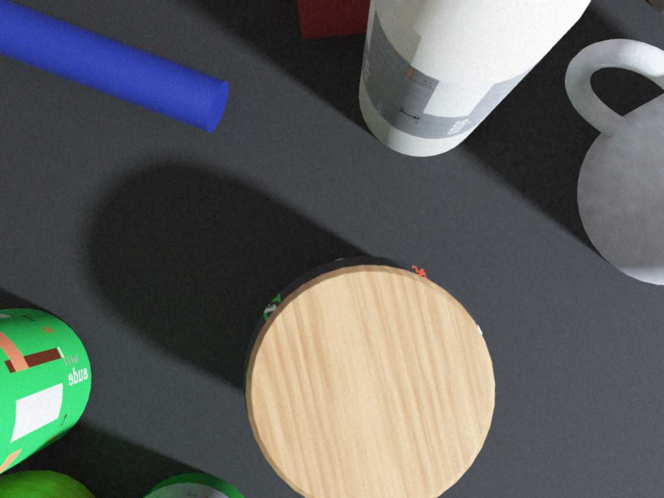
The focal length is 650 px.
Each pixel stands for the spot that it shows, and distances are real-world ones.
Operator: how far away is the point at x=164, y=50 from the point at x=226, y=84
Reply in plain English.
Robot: As the crow flies, the point at x=226, y=84 to the point at x=164, y=50 is 41 mm.
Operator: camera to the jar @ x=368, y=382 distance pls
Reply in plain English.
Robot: The camera is separated from the jar @ x=368, y=382 by 197 mm.
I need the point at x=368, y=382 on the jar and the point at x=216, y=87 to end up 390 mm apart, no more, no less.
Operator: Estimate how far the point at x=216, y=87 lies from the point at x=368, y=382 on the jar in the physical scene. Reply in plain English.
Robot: The point at x=368, y=382 on the jar and the point at x=216, y=87 are 158 mm apart.
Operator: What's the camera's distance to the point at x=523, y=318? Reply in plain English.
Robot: The range from the camera to the point at x=523, y=318 is 307 mm.
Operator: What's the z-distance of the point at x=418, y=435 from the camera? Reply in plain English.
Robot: The point at x=418, y=435 sits 196 mm from the camera.
